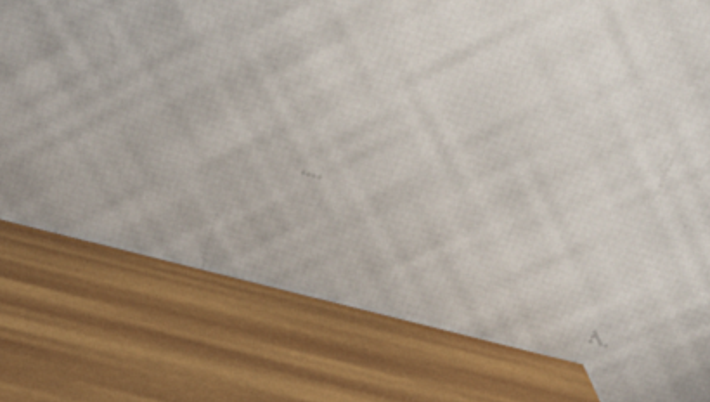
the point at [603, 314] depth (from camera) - 96 mm
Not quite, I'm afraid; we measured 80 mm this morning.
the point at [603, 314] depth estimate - 80 mm
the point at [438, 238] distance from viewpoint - 77 mm
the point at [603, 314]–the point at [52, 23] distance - 43 mm
